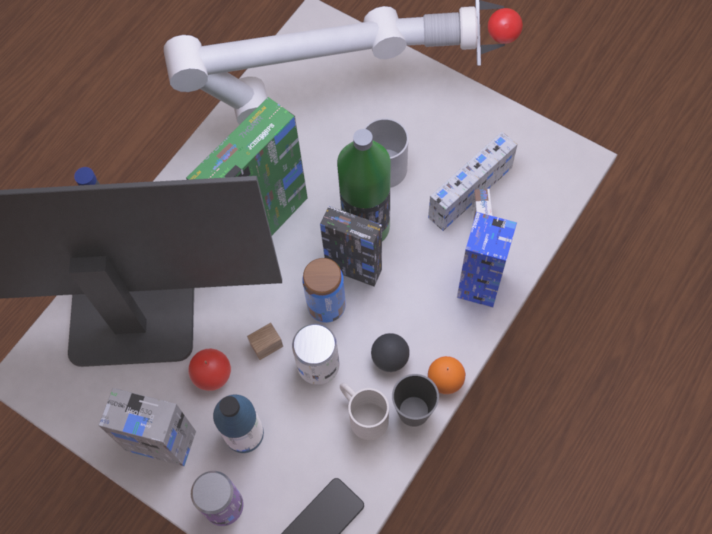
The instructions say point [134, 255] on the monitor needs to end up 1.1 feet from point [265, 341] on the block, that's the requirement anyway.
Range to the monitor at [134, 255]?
4.8 feet
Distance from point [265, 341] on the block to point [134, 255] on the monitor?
1 foot
